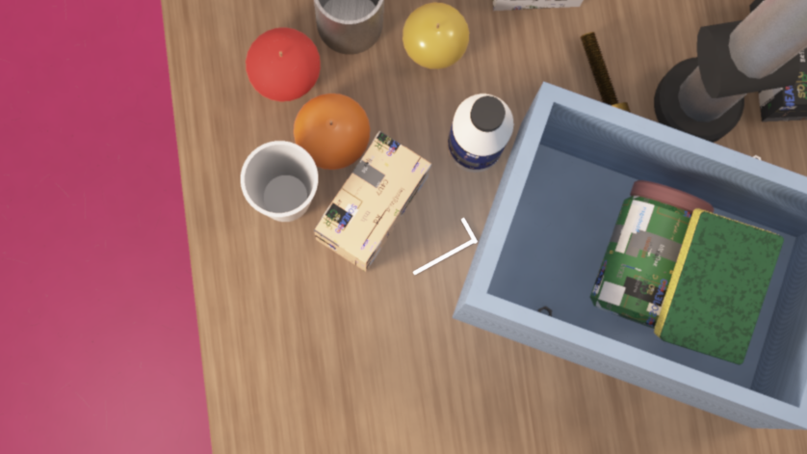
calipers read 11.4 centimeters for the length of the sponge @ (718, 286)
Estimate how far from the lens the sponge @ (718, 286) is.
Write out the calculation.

True span ≈ 11.4 cm (your figure)
Edges: (696, 351), (739, 222)
Span in the image = sqrt((739 - 696)^2 + (351 - 222)^2) = 136 px
Focal length ≈ 1370 px
Depth = focal length * true span / span in the image = 1370 * 11.4 / 136 = 114.8 cm
